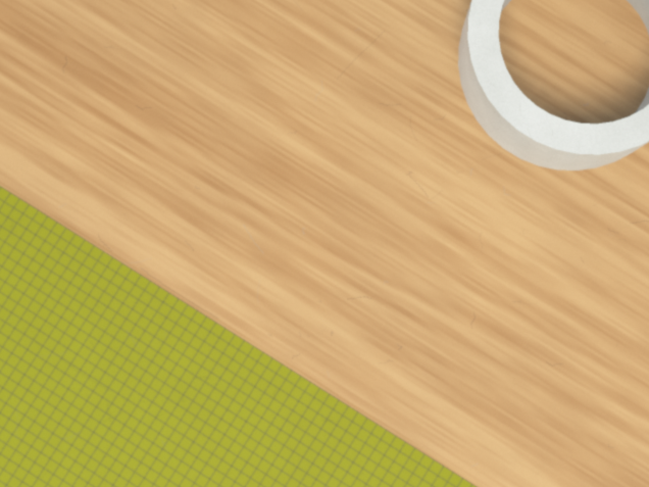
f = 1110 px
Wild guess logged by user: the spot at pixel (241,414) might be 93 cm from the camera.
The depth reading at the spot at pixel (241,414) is 119 cm.
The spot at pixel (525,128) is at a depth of 45 cm.
